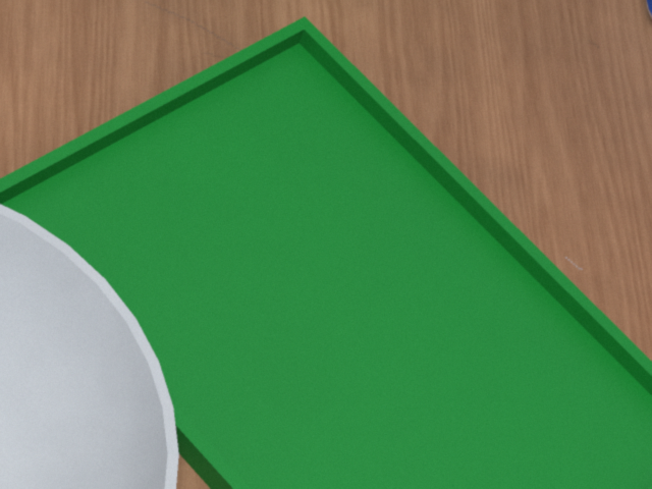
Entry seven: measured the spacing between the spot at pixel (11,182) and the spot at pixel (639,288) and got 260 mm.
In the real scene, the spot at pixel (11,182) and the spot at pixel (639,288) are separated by 260 mm, point to point.
